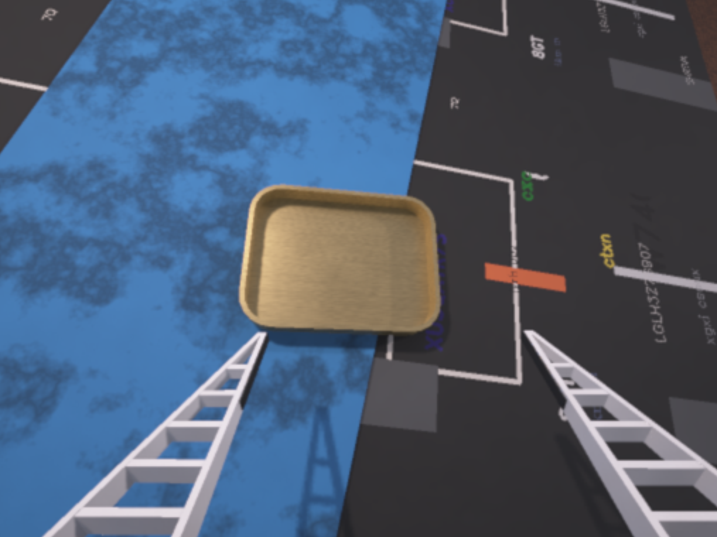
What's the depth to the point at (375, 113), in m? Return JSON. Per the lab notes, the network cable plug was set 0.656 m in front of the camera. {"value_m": 0.261}
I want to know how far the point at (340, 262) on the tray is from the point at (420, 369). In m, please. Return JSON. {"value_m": 0.079}
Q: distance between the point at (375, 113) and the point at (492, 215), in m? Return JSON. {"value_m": 0.112}
